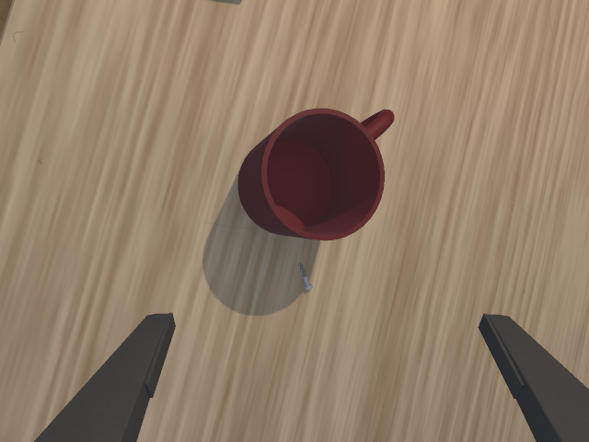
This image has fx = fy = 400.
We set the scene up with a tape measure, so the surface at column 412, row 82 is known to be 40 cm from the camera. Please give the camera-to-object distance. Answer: 40 cm
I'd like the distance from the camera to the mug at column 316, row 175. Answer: 36.4 cm
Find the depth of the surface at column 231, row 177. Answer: 34.6 cm
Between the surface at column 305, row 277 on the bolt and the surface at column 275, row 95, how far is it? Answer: 16.6 cm
